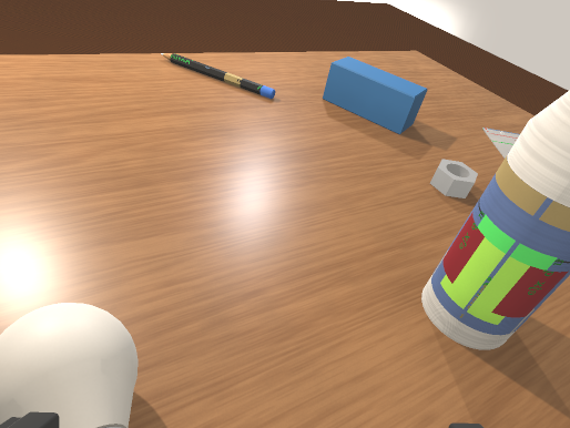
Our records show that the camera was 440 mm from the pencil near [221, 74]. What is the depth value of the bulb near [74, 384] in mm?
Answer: Along the camera's viewing axis, the bulb near [74, 384] is 129 mm out.
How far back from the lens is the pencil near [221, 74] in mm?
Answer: Relative to the camera, the pencil near [221, 74] sits at a depth of 440 mm.
